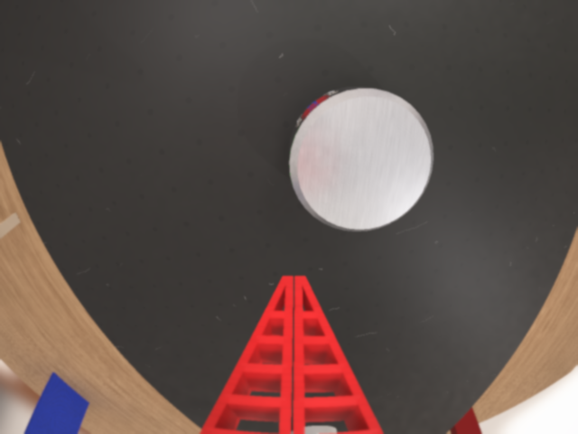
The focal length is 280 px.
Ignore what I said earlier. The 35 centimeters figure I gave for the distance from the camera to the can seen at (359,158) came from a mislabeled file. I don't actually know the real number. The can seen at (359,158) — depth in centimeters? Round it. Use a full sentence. Seen from the camera, the can seen at (359,158) lies at a depth of 14 centimeters.
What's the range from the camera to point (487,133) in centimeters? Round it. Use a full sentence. The camera sees point (487,133) at a depth of 16 centimeters.
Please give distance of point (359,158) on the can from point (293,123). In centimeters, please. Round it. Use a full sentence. From point (359,158) on the can to point (293,123) it is 5 centimeters.
